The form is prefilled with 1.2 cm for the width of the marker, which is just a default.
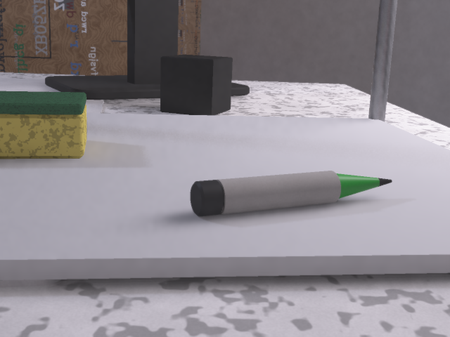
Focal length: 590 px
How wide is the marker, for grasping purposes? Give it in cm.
About 1.4 cm.
